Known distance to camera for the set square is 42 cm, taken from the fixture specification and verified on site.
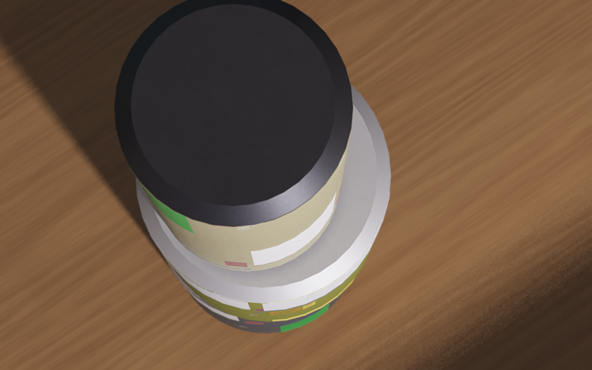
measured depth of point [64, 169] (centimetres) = 78.5
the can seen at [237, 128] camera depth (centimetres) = 42.9
